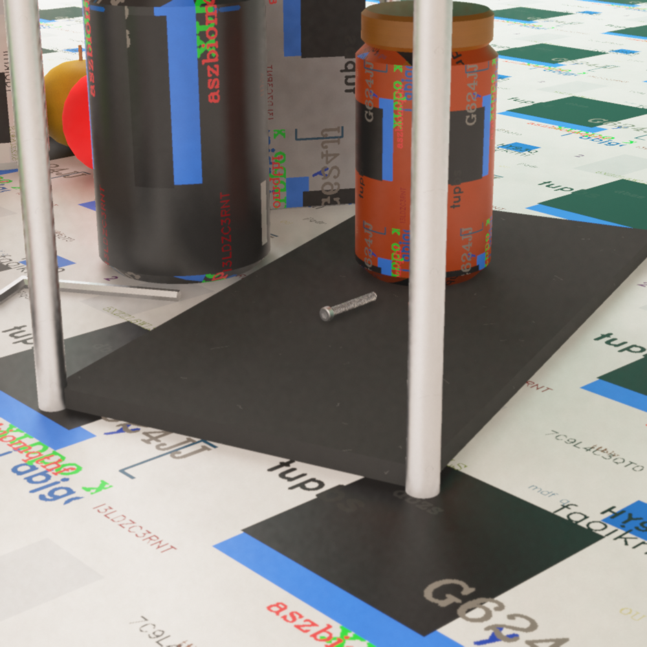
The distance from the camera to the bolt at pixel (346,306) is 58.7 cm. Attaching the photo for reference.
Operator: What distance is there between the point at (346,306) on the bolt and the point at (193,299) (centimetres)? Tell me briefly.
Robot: 8.4 cm
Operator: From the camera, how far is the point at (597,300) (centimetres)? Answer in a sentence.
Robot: That's 61.5 cm.
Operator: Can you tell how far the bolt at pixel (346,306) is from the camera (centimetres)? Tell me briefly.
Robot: 58.7 cm, as you mentioned.
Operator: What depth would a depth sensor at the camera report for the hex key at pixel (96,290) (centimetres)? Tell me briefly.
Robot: Depth: 63.8 cm.
